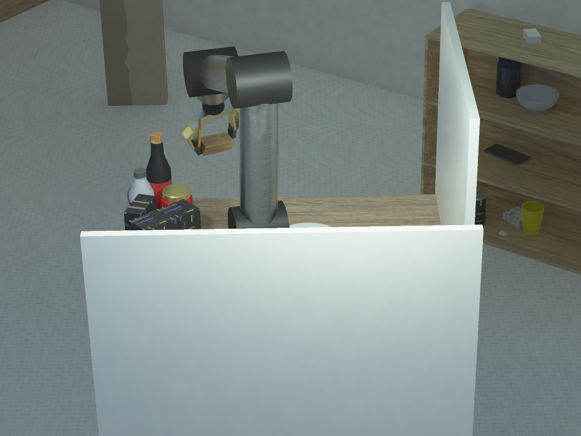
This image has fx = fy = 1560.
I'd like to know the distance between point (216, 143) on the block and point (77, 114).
About 2.76 m.
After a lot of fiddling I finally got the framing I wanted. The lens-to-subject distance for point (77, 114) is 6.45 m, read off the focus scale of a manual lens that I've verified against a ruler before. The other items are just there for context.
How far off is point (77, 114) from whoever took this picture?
6.45 m.
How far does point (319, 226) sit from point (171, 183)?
About 0.37 m.
